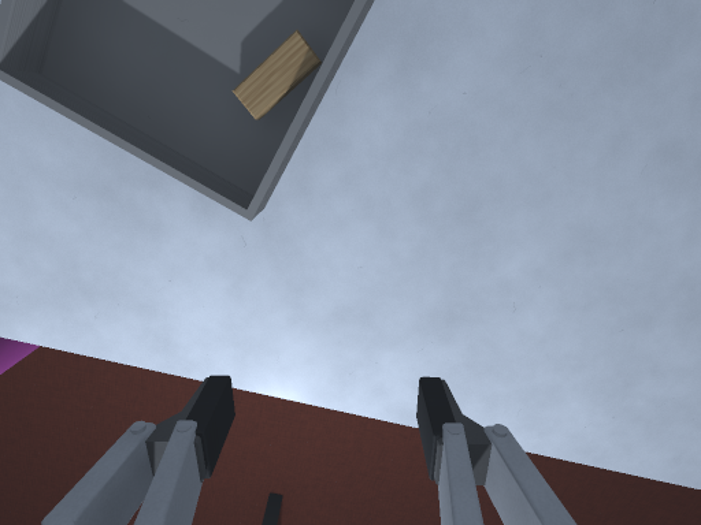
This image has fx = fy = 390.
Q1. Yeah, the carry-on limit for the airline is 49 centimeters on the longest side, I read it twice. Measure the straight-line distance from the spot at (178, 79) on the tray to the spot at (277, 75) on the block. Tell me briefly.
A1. Somewhere around 6.1 centimeters.

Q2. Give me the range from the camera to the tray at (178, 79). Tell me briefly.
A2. 22.3 centimeters from the camera.

